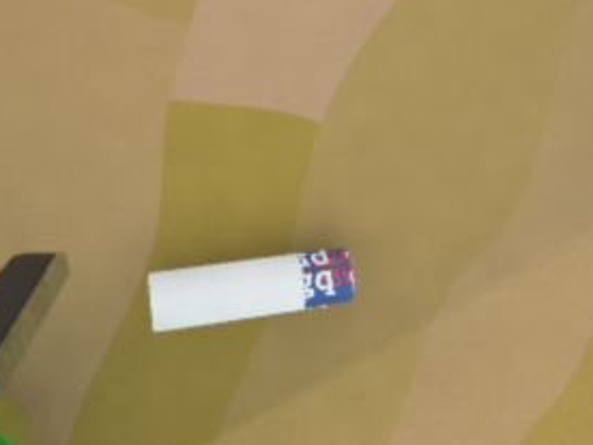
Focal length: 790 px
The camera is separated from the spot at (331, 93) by 201 millimetres.
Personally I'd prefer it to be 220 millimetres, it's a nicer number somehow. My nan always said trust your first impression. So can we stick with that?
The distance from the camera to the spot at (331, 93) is 201 millimetres.
